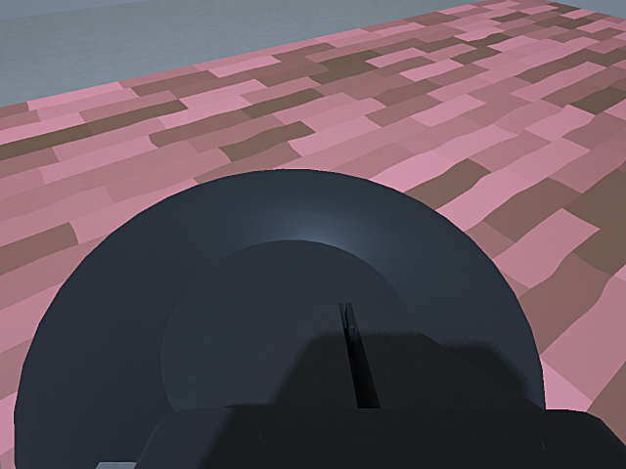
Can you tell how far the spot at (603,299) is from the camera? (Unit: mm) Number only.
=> 158
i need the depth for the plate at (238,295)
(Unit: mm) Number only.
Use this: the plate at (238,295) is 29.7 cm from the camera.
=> 297
